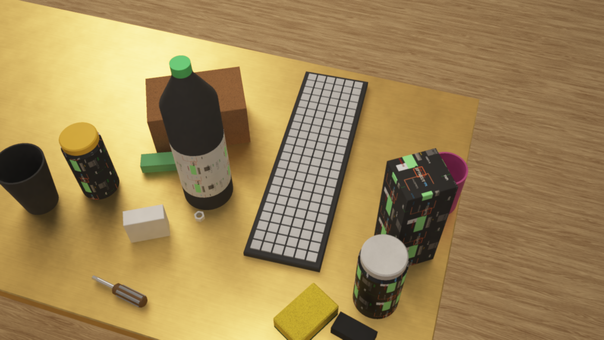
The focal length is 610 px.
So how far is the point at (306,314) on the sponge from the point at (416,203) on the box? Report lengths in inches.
9.6 inches
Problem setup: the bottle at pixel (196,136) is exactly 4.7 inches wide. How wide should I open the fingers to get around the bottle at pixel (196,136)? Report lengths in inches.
4.7 inches
